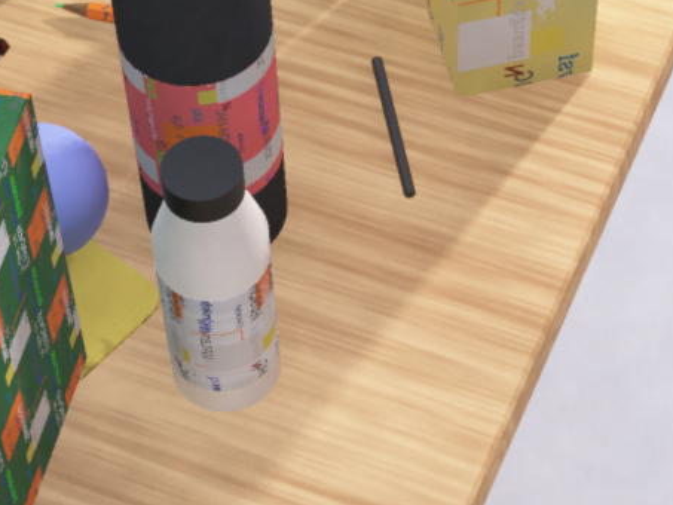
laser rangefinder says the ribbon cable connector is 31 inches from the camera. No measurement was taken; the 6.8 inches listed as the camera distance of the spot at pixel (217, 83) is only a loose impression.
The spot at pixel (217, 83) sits 34.5 inches from the camera.
